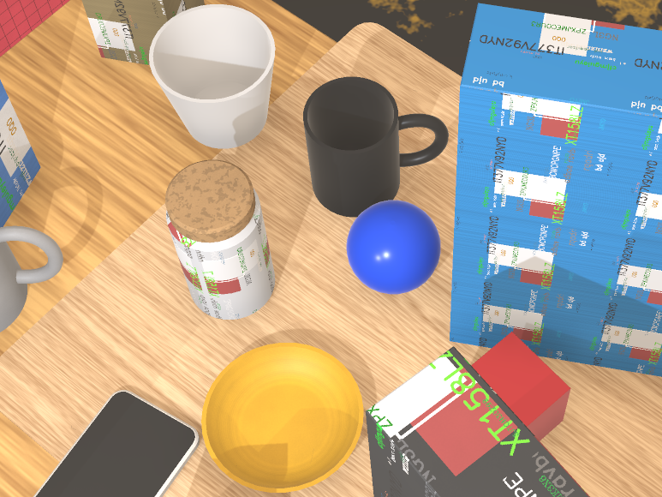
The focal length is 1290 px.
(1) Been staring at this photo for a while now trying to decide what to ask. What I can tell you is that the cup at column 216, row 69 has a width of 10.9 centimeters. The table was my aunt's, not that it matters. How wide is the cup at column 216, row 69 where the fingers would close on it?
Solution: 10.9 centimeters
